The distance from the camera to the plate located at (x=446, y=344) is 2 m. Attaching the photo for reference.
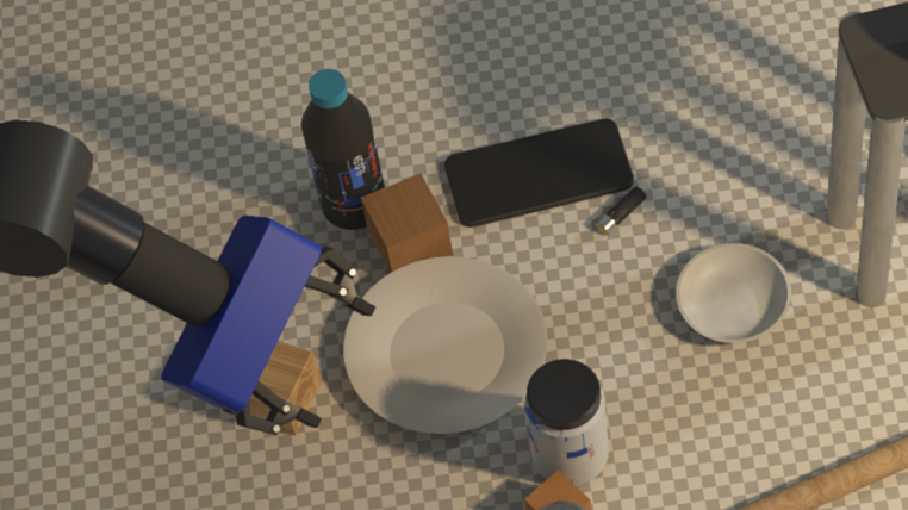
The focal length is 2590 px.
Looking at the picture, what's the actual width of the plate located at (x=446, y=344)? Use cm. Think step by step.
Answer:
Depth ≈ 200.0 cm (from the question)
Endpoints: (345, 353), (546, 336)
Size in the image = √((546 - 345)² + (353 - 336)²) = 202 px
Physical size = depth × size in the image / focal length = 200.0 × 202 / 2590 = 15.6 cm
